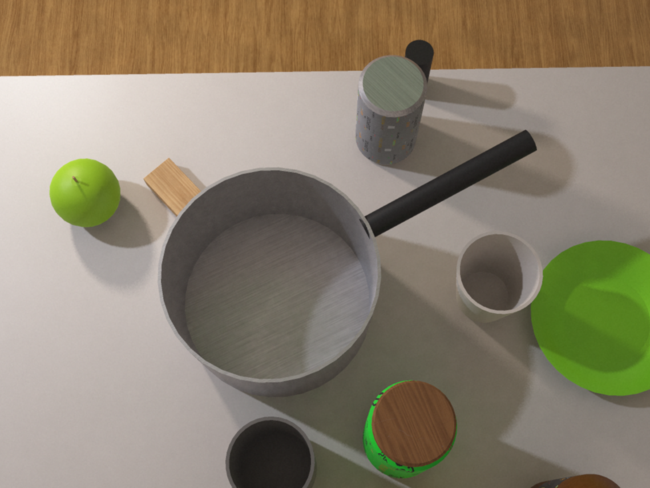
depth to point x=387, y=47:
66.6 inches
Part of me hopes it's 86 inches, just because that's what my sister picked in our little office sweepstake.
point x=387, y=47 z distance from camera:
66.6 inches
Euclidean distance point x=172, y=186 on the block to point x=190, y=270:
3.6 inches
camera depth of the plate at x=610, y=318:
33.8 inches
